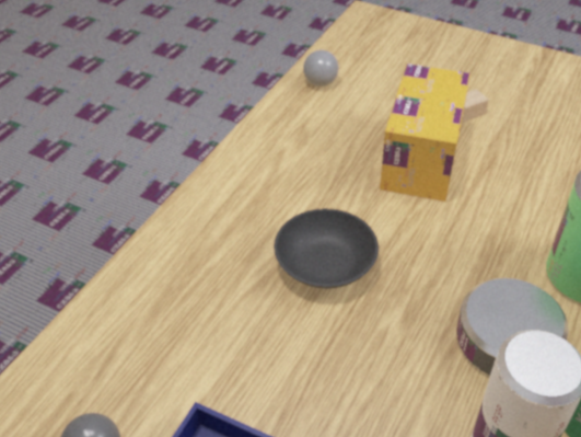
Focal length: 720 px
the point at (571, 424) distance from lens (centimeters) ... 52.7
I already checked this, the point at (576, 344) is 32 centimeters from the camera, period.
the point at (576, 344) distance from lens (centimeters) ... 32
